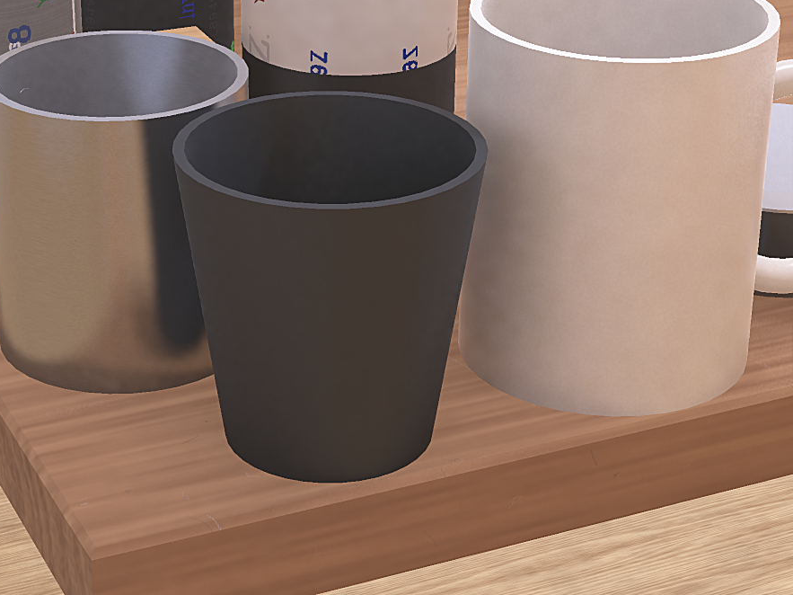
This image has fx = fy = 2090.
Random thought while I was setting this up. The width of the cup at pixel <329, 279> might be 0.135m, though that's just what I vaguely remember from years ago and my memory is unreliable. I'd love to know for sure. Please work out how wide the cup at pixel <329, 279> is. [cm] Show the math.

Depth ≈ 53.1 cm
Edges: (192, 258), (456, 310)
Size in pixels = √((456 - 192)² + (310 - 258)²) = 269 px
Real size = depth × size in pixels / focal length = 53.1 × 269 / 2090 = 6.8 cm
